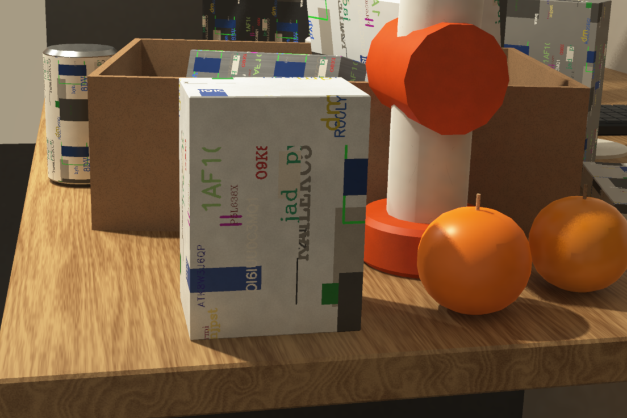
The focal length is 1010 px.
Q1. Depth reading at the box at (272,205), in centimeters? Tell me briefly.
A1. The box at (272,205) is at a depth of 57.1 cm.

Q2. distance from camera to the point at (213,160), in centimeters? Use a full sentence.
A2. The camera is separated from the point at (213,160) by 55.7 cm.

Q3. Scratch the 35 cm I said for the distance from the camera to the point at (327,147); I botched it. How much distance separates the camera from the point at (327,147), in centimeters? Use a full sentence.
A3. The camera sees the point at (327,147) at a depth of 56.9 cm.

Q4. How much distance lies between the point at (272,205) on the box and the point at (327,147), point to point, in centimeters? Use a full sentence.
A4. Measured in 3D, the distance from the point at (272,205) on the box to the point at (327,147) is 4.5 cm.

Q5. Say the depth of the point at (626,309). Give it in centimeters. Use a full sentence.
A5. The point at (626,309) has a depth from the camera of 65.2 cm.

